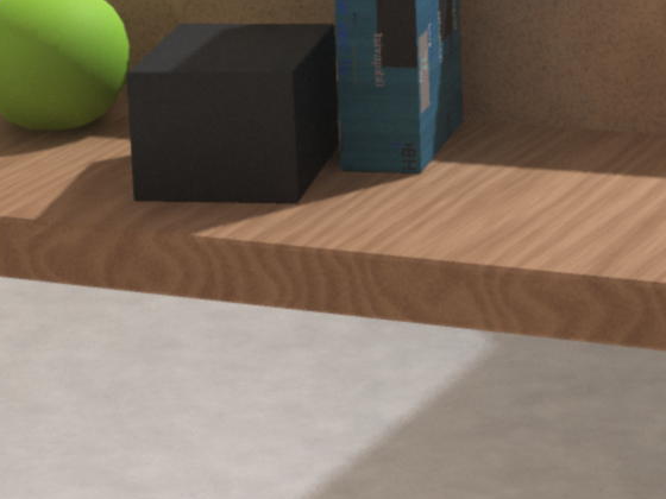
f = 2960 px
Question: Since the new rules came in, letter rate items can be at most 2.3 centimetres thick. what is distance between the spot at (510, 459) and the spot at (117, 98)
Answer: It comes to 218 centimetres.

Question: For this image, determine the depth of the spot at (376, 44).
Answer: Its depth is about 140 centimetres.

